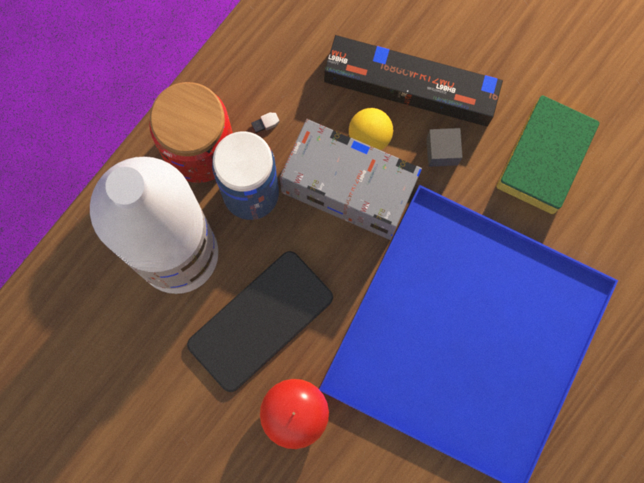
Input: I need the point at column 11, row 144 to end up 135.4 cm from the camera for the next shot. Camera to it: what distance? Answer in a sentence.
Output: The z-distance from the camera to the point at column 11, row 144 is 179.1 cm.
